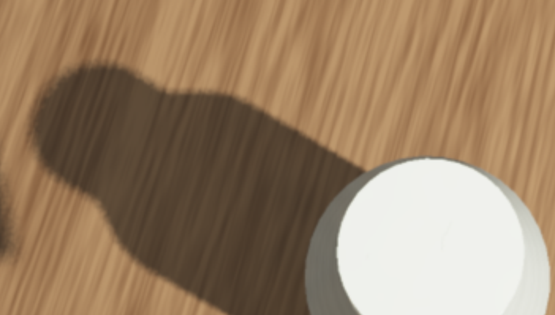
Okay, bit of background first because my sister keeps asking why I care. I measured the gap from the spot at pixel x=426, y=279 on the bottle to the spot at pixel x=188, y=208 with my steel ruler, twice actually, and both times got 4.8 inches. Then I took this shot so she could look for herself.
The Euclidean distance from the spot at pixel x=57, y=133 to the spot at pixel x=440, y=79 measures 3.9 inches.
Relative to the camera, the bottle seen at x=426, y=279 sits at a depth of 8 inches.
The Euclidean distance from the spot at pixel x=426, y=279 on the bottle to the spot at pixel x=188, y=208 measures 4.8 inches.
